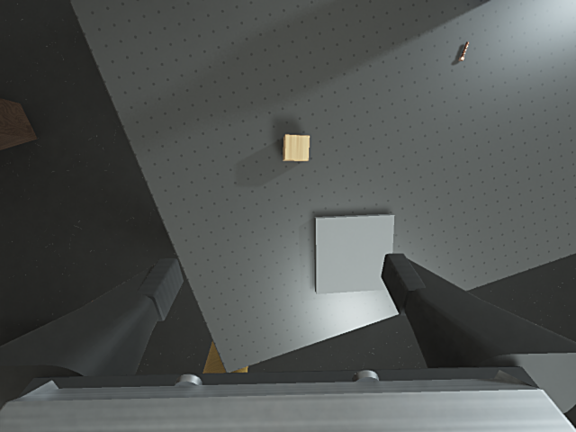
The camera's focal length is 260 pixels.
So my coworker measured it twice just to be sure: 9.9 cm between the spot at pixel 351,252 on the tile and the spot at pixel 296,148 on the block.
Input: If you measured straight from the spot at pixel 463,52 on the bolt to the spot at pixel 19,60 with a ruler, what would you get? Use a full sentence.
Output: The straight-line distance between the spot at pixel 463,52 on the bolt and the spot at pixel 19,60 is 96.3 cm.
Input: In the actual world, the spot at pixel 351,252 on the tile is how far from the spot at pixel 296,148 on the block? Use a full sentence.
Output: A string stretched from the spot at pixel 351,252 on the tile to the spot at pixel 296,148 on the block would measure 9.9 cm.
